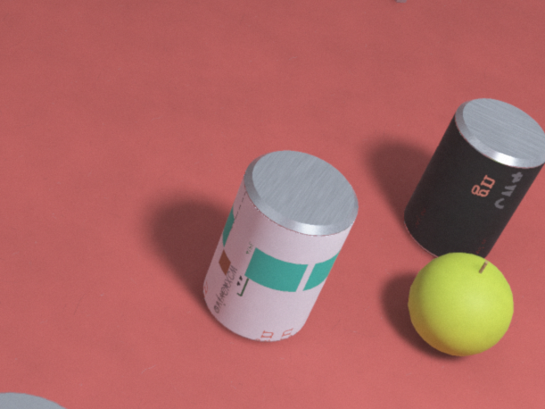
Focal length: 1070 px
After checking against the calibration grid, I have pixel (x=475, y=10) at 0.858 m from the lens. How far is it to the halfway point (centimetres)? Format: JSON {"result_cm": 42.9}
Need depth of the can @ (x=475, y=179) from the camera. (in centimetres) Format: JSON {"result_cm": 58.2}
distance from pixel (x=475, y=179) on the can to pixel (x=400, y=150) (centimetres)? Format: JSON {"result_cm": 11.5}
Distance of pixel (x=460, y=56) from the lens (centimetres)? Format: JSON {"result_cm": 79.9}
